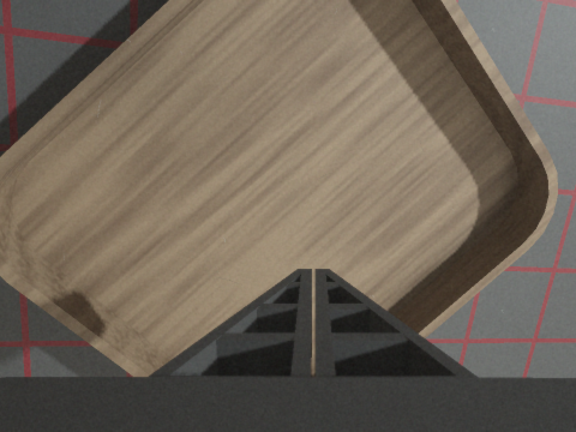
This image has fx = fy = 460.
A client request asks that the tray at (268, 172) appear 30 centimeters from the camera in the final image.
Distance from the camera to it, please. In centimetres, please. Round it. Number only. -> 22
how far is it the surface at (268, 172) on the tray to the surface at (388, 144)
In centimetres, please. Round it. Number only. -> 6
